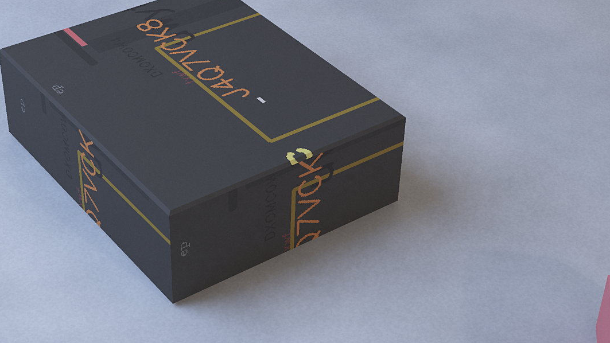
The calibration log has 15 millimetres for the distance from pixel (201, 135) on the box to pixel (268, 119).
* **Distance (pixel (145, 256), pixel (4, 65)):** 62 millimetres
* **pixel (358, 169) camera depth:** 259 millimetres
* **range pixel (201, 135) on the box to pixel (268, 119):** 15 millimetres
